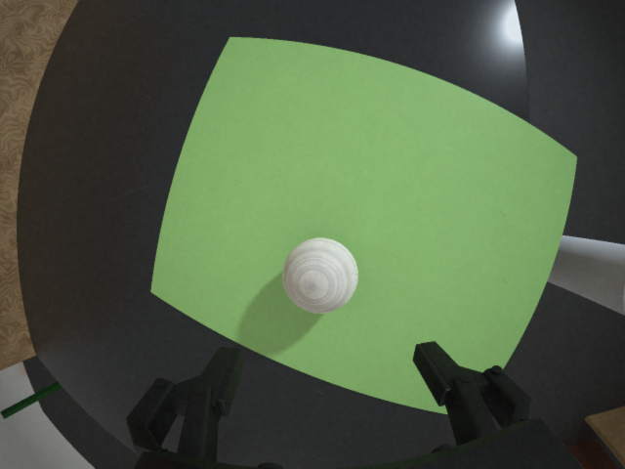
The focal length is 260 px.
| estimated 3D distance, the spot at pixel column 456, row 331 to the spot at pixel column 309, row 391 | 159 mm. |
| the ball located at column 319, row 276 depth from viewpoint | 166 mm. |
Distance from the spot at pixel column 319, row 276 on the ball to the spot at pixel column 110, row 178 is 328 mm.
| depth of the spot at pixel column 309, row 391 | 252 mm. |
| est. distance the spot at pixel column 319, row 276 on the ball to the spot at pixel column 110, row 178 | 328 mm. |
